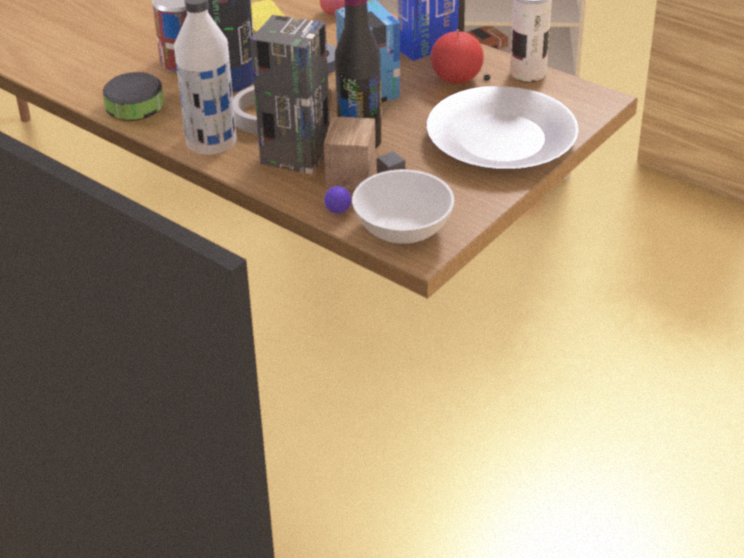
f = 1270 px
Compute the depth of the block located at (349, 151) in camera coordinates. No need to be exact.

approx. 5 ft

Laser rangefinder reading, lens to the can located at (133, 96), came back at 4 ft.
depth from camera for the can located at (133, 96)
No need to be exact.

4 ft

